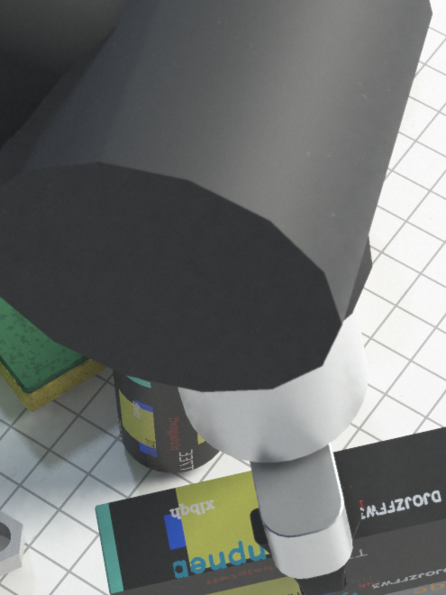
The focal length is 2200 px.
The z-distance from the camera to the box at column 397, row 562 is 857 millimetres.
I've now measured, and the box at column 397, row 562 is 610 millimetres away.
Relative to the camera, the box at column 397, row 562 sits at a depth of 610 millimetres.
